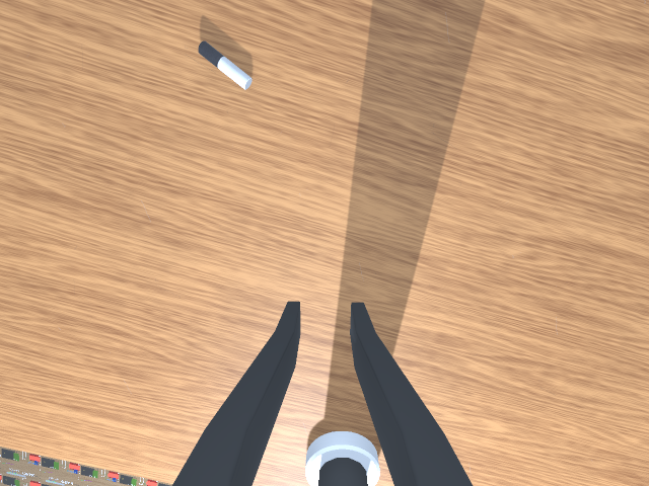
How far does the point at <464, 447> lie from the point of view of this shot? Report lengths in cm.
About 34.4cm.
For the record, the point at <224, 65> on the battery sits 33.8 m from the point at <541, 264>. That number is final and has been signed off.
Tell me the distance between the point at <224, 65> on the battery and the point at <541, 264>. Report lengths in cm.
That 33.8 m doesn't fit this picture. I'd estimate 33.8cm.
